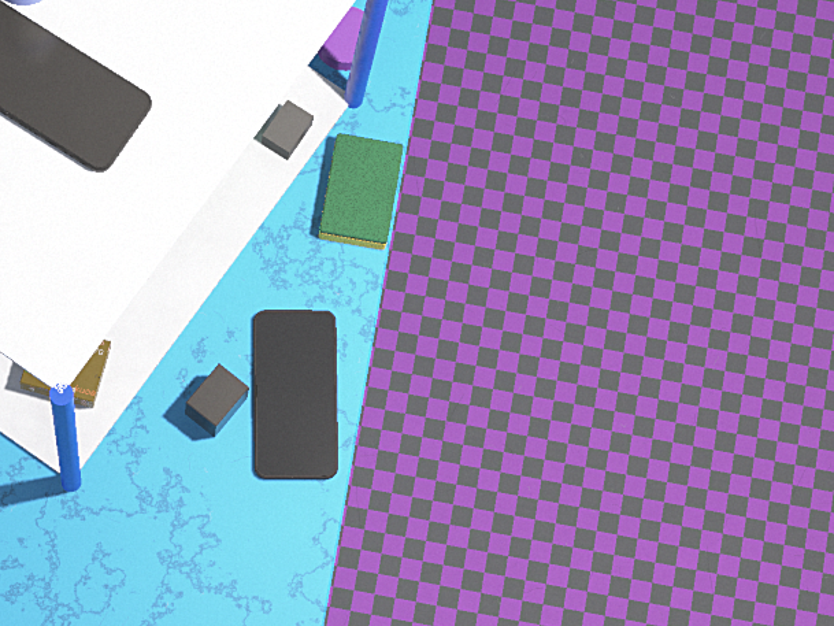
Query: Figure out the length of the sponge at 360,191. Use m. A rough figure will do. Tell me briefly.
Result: 0.1 m, roughly.
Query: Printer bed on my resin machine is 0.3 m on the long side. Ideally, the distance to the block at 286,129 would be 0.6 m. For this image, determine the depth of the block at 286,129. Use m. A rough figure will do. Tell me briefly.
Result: 2.2 m.
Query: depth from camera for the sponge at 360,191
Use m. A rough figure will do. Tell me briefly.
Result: That's 2.2 m.
